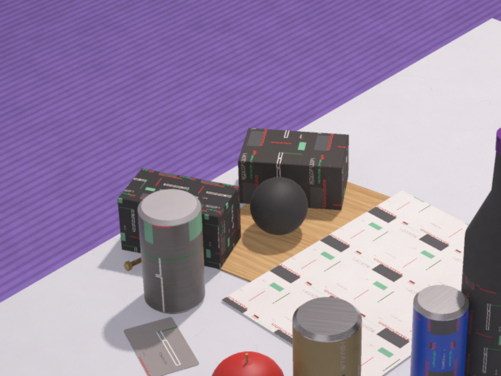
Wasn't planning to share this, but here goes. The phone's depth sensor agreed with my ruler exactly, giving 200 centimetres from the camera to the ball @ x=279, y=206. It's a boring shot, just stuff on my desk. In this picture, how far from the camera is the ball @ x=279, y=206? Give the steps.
Distance from the camera ~ 200.0 cm, as given
Answer: 200.0 cm
